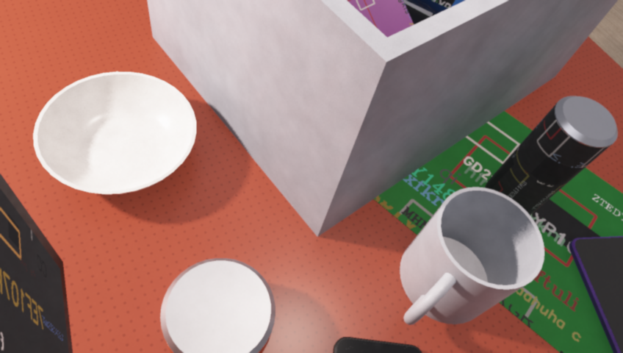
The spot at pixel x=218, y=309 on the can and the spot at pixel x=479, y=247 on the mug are 0.24 m apart.
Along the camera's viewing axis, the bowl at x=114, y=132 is 0.46 m out.
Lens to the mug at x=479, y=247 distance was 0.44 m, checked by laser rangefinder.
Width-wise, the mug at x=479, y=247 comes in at 0.08 m.
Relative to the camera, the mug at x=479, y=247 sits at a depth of 0.44 m.
